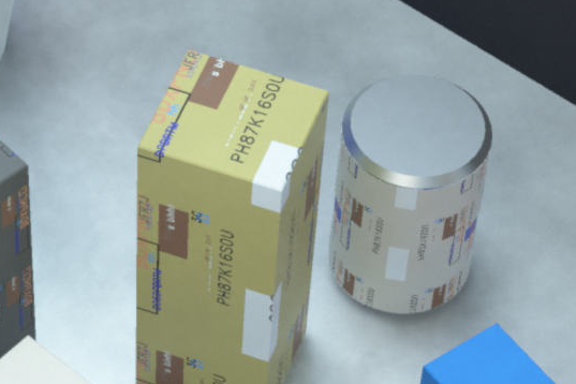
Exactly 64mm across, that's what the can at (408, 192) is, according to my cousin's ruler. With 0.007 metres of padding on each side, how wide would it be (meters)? 0.078 metres.
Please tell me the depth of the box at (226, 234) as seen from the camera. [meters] 1.036 metres.
